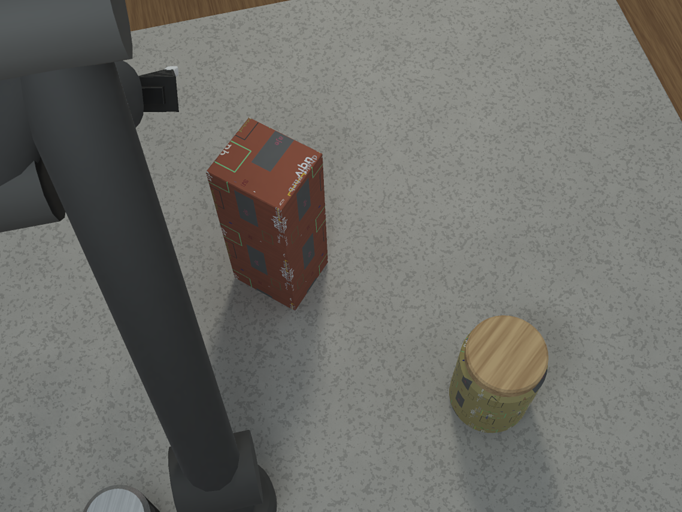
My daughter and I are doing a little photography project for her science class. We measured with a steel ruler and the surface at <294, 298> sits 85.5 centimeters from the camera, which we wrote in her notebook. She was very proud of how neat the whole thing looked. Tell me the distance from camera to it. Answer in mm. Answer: Using the given value, 855 mm.
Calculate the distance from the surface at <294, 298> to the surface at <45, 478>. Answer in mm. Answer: I get 287 mm.
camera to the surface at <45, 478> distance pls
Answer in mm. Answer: 802 mm from the camera.
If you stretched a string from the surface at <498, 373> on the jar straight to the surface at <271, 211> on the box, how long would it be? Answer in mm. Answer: It comes to 234 mm.
